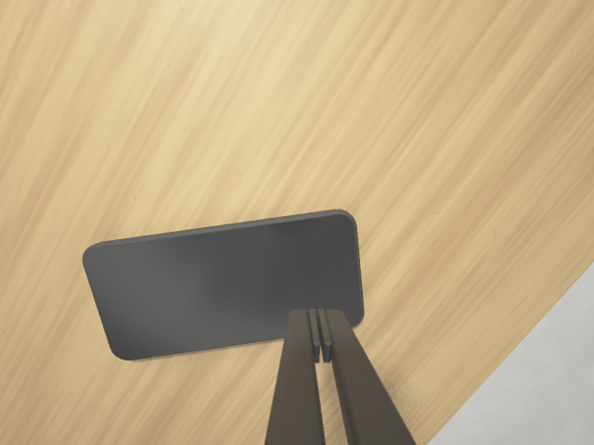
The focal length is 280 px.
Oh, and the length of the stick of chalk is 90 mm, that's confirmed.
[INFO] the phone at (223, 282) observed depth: 156 mm
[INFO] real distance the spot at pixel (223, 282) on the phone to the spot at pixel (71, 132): 107 mm
